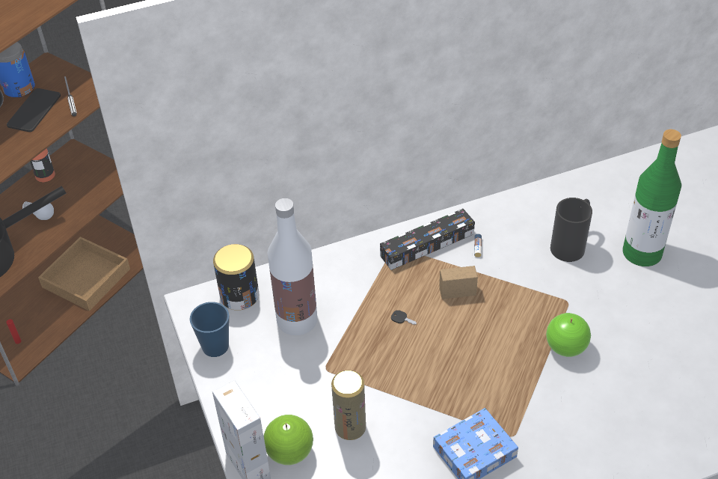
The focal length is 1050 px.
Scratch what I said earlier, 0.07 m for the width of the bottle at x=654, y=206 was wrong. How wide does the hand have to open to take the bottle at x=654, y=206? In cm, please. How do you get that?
Distance ≈ 189.5 cm
Edge pixels: (636, 192), (676, 202)
Span in the image = sqrt((676 - 636)^2 + (202 - 192)^2) = 41 px
True span = distance * span in the image / focal length = 189.5 * 41 / 1050 = 7.4 cm
